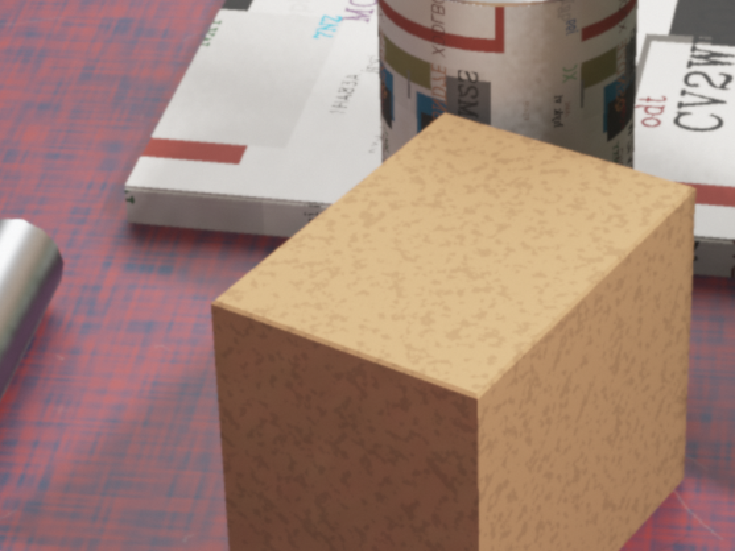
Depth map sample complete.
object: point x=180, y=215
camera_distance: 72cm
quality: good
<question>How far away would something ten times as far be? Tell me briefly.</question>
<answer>That would be 720cm.</answer>
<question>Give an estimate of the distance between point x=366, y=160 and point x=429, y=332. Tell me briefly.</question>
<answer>The distance from point x=366, y=160 to point x=429, y=332 is 19.1cm.</answer>
